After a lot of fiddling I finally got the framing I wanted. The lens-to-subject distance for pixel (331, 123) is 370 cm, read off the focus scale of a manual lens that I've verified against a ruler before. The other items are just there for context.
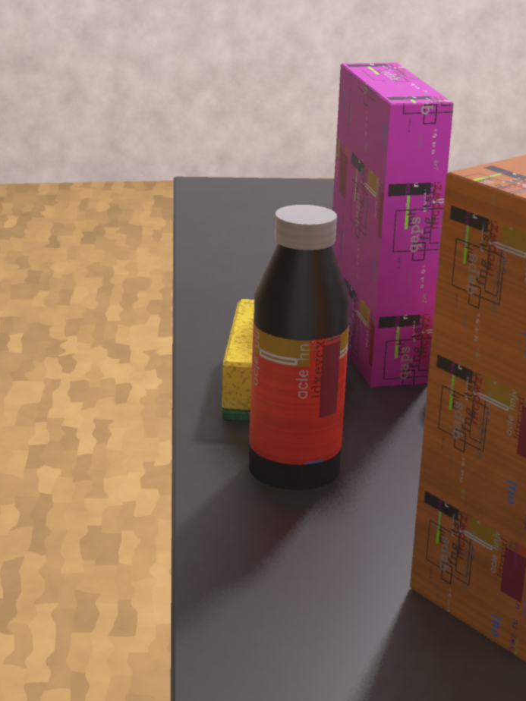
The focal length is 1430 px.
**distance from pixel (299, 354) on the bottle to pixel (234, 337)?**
It comes to 12.7 cm.

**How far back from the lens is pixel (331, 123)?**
I'll go with the given 370 cm.

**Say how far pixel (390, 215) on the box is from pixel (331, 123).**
Straight line: 291 cm.

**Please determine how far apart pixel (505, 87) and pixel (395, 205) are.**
I get 302 cm.

